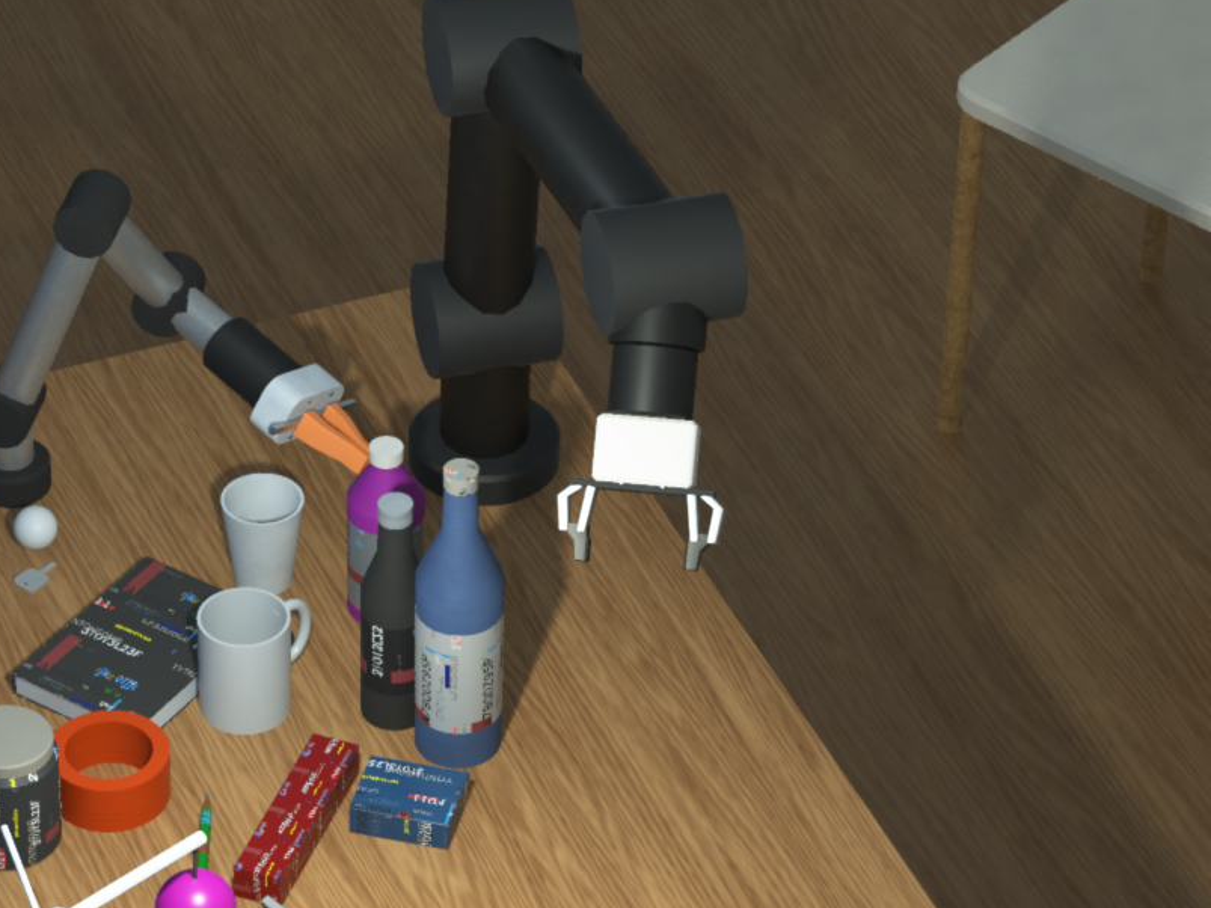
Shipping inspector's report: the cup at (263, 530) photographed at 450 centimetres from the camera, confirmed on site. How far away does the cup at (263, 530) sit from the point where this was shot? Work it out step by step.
Depth: about 450.0 cm (from the question)
No estimate is needed, so the answer is 450.0 cm.
